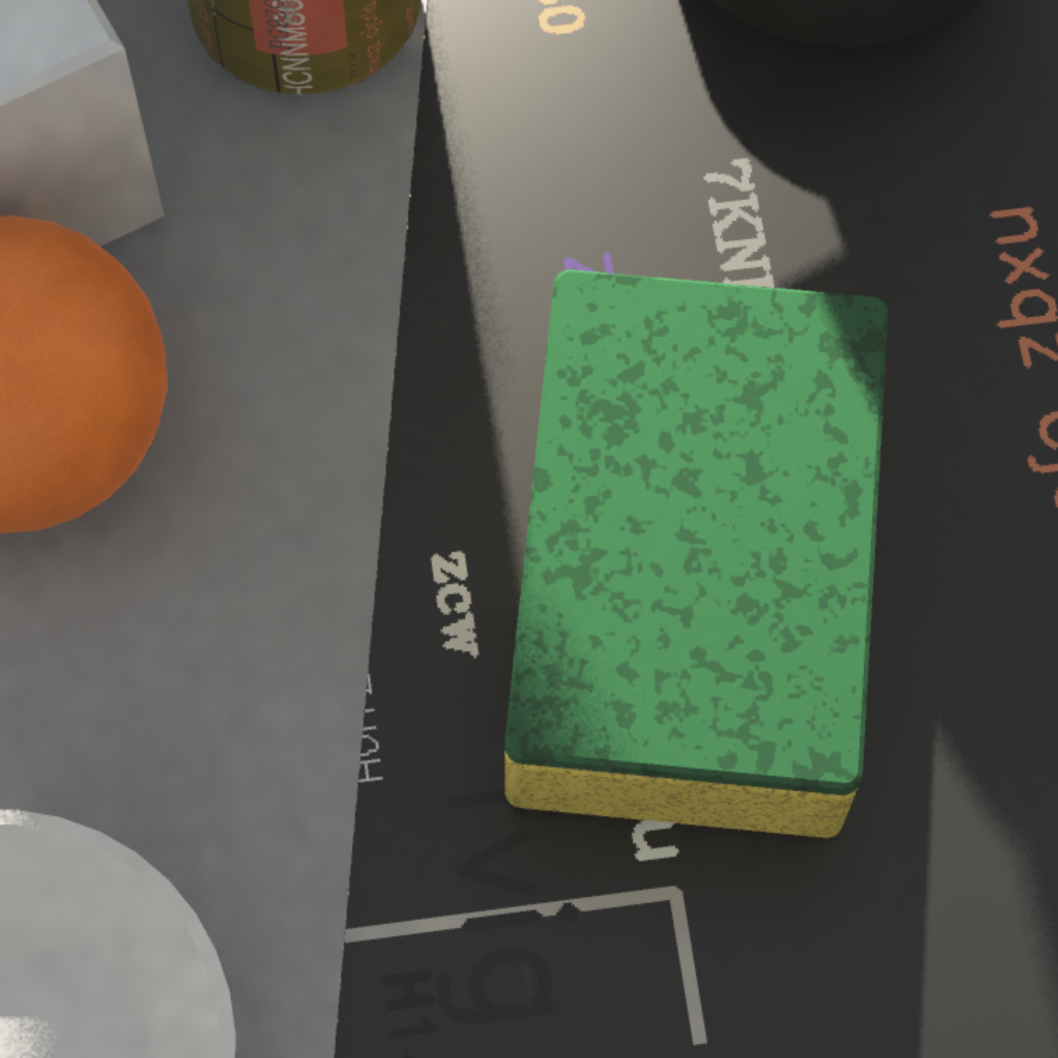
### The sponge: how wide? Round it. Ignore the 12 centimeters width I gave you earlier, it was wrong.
7 centimeters.

